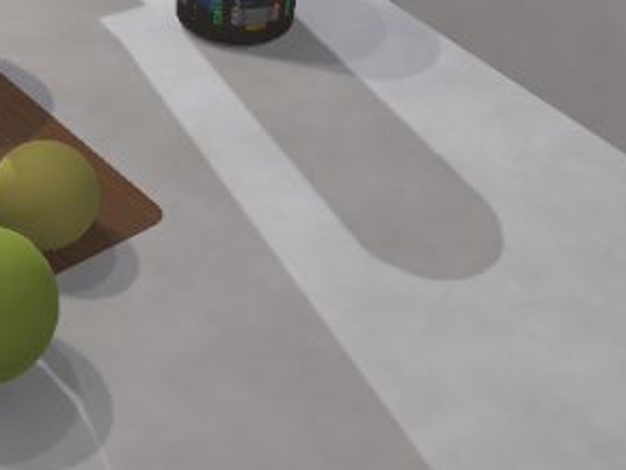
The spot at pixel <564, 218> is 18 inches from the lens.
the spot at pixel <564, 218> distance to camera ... 18 inches
